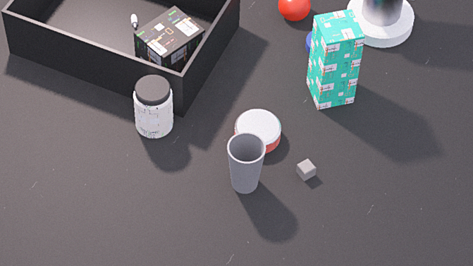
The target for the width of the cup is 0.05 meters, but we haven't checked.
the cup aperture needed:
0.06 meters.
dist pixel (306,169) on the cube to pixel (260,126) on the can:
0.12 meters.
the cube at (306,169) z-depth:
1.86 meters.
